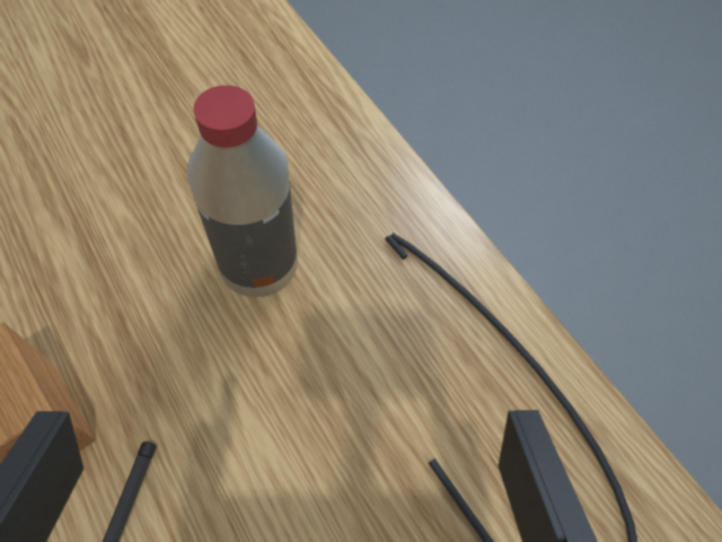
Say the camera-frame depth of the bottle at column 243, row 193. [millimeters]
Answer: 310 mm
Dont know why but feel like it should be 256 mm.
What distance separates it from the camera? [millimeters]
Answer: 310 mm
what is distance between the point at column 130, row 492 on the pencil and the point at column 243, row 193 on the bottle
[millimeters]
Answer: 186 mm
